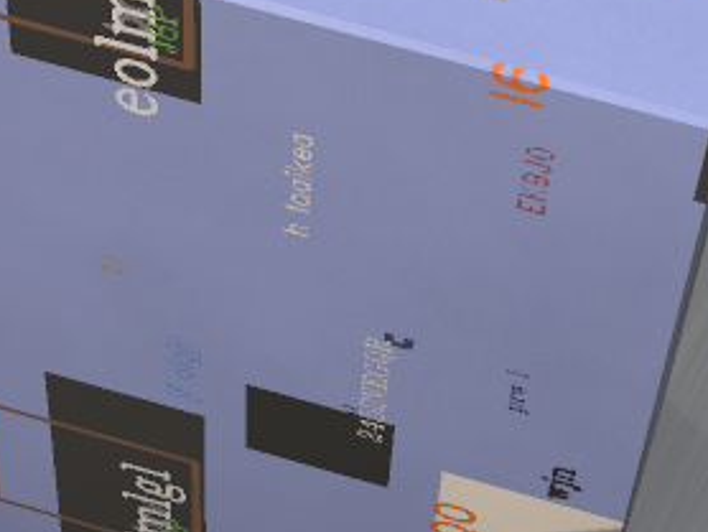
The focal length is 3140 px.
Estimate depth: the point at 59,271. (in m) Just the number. 0.377
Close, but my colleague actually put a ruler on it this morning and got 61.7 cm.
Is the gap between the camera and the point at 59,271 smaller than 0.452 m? No.
